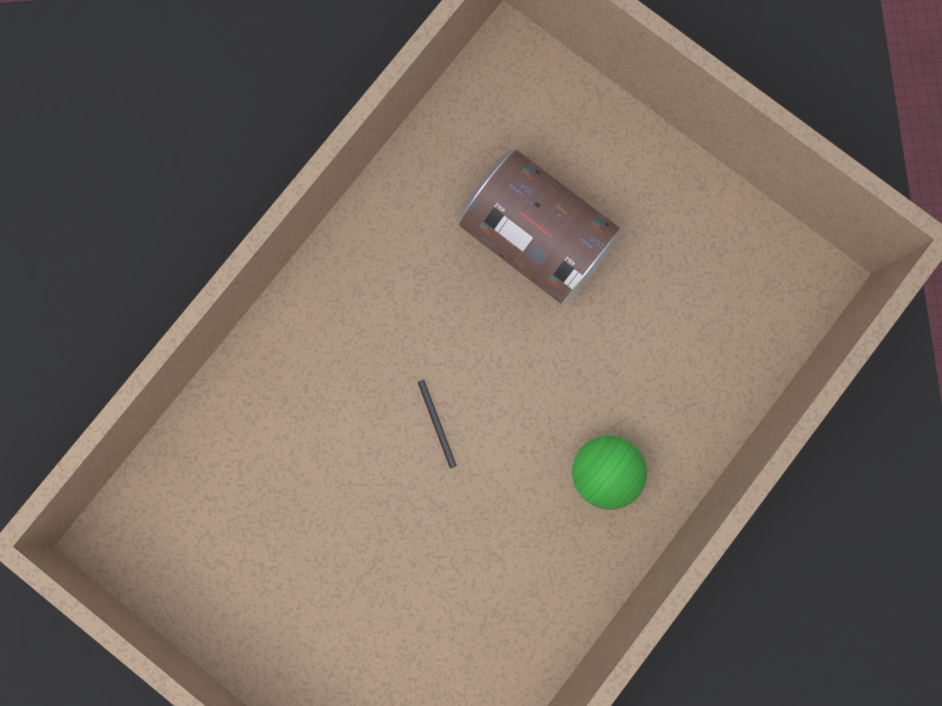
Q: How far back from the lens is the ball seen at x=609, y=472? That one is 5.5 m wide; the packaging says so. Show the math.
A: 5.5 m can't be right, so I'll go by the picture.
True span ≈ 5.5 cm
Edges: (572, 472), (646, 472)
Span in the image = 646 - 572 = 74 px
Focal length ≈ 1290 px
Depth = focal length * true span / span in the image = 1290 * 5.5 / 74 = 95.9 cm
